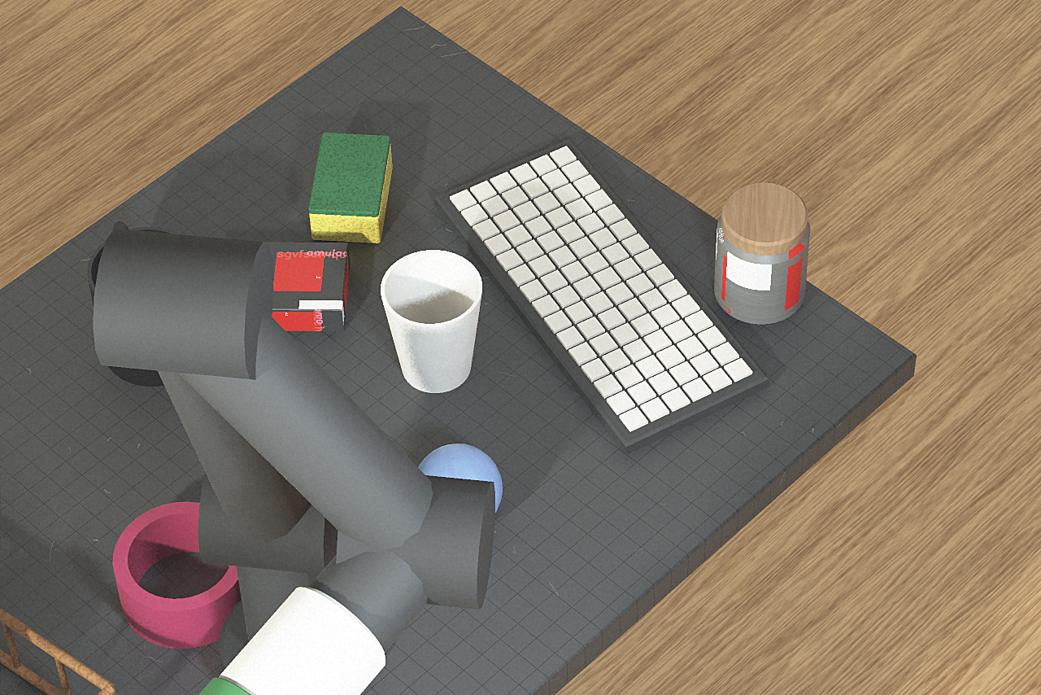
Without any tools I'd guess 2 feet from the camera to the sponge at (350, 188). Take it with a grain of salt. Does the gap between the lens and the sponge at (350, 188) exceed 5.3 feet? yes
